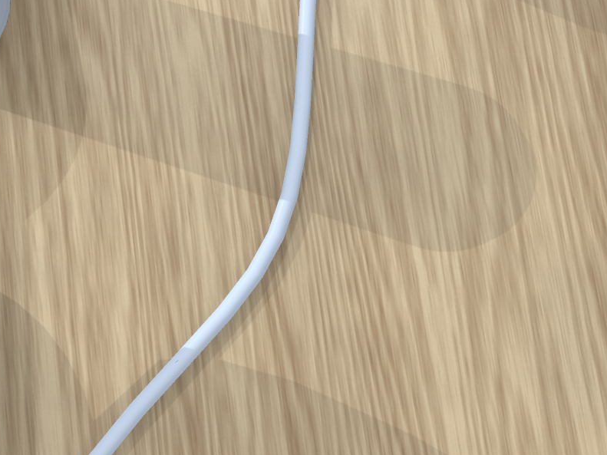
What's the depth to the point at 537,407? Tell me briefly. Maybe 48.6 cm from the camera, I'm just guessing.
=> Around 38 cm.
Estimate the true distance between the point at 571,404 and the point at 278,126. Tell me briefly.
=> Approximately 13.6 cm.
